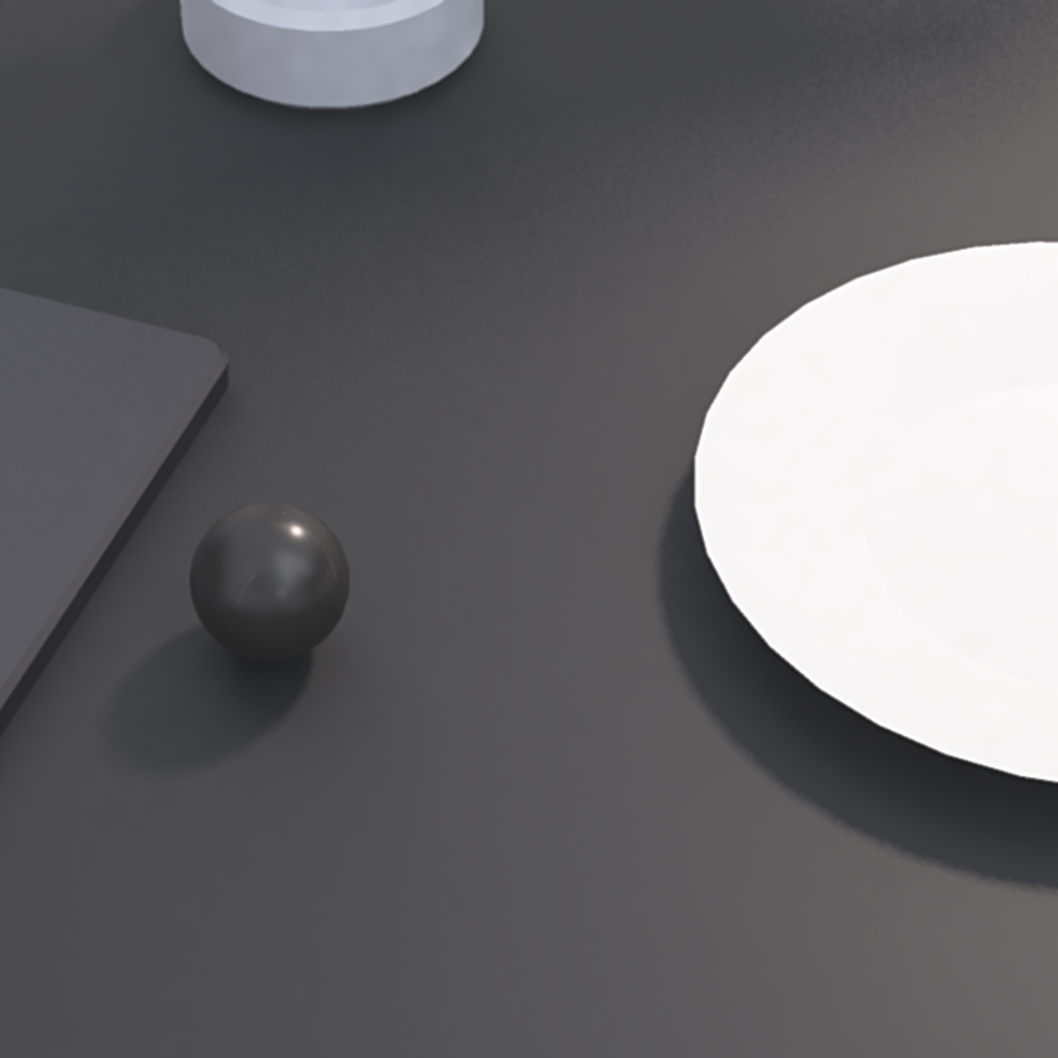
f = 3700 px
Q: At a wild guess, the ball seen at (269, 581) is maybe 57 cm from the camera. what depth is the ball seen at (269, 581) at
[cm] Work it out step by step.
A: True span ≈ 3.9 cm
Endpoints: (190, 580), (348, 580)
Span in the image = 348 - 190 = 158 px
Distance from the camera = focal length × true span / span in the image = 3700 × 3.9 / 158 = 91.3 cm
